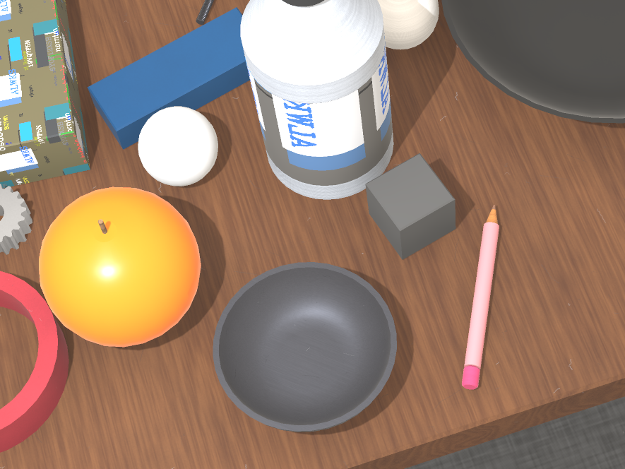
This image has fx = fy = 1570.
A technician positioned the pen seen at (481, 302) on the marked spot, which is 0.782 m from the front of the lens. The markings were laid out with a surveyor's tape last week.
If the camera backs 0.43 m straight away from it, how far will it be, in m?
It works out to 1.212 m.

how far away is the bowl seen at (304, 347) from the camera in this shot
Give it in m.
Seen from the camera, the bowl seen at (304, 347) lies at a depth of 0.784 m.

